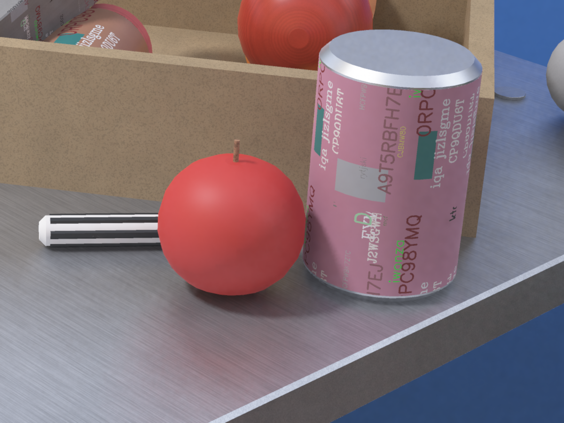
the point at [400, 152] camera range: 67.6 cm
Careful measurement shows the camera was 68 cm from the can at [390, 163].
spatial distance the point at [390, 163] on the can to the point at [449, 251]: 6 cm
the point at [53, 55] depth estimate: 77.4 cm
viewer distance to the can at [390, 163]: 68 cm
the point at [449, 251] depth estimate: 71.3 cm
